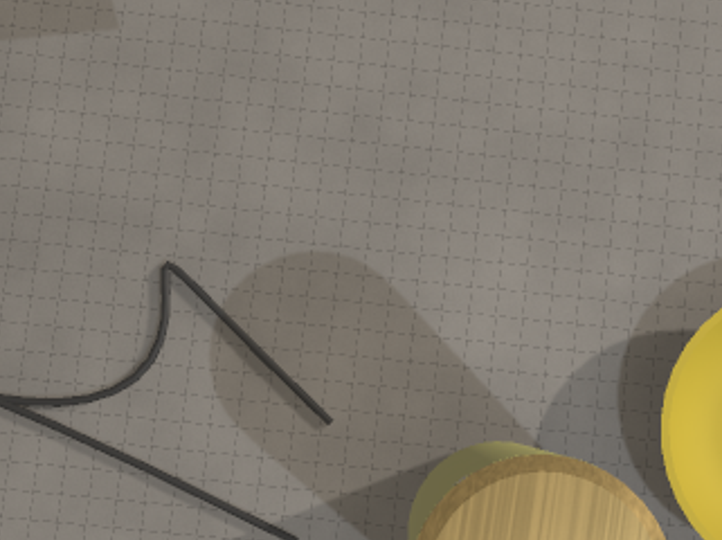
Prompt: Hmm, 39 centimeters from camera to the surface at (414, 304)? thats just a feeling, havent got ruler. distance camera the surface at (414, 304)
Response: ~35.1 centimeters

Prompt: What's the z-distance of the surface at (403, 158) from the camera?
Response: ~36 centimeters

